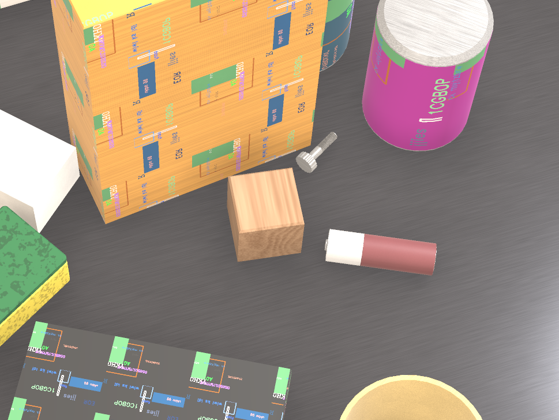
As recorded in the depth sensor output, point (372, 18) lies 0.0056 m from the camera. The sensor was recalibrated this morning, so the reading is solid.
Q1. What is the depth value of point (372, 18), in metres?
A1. About 1.101 m, going by the photo. Is 0.0056 m a typo?

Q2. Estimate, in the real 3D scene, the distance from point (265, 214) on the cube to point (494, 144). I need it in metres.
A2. 0.183 m

